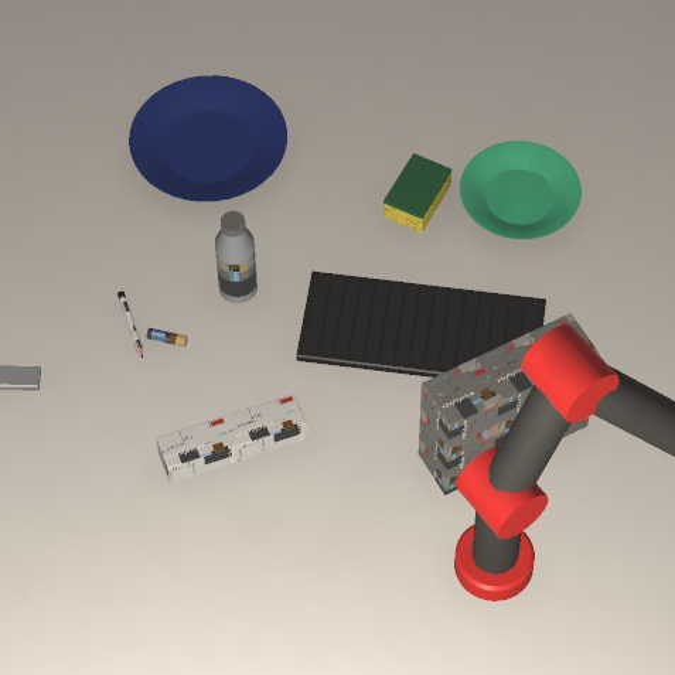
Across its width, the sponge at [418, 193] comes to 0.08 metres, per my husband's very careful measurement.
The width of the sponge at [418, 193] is 0.08 metres.
